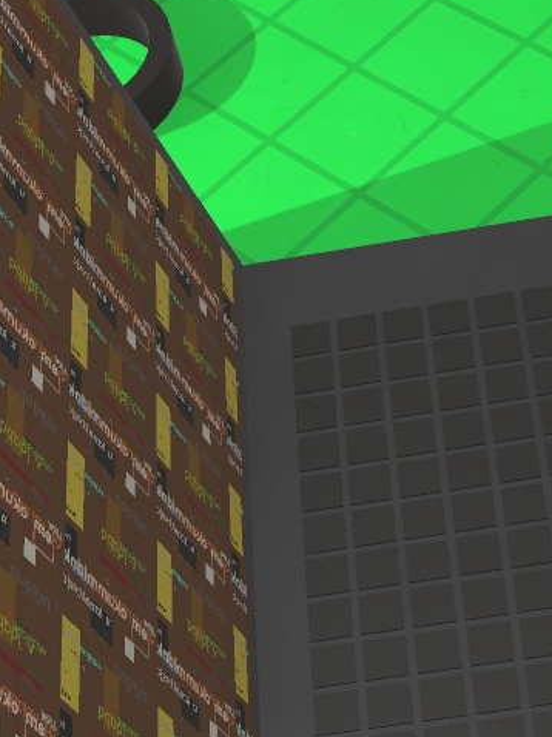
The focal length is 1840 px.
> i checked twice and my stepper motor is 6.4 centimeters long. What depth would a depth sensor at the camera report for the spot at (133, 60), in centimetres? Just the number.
89.8
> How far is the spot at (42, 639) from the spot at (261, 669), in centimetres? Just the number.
17.1
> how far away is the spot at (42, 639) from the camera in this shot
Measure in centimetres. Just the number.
50.8
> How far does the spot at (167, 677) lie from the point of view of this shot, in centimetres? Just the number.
58.3
